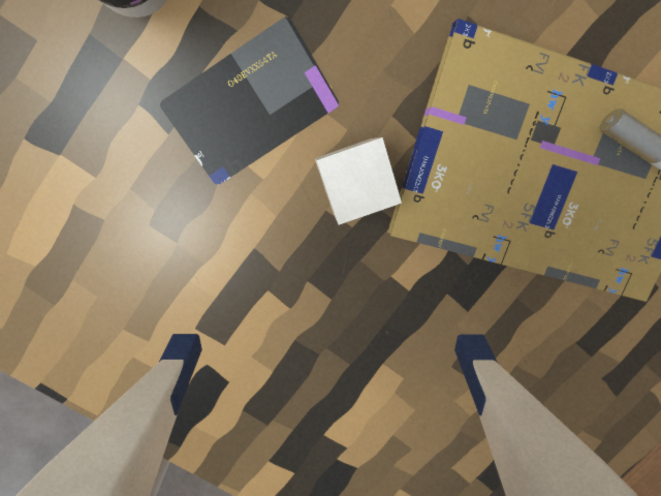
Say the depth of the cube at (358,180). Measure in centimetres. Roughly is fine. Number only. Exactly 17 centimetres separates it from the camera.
17
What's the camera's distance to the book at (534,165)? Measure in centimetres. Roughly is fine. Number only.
20
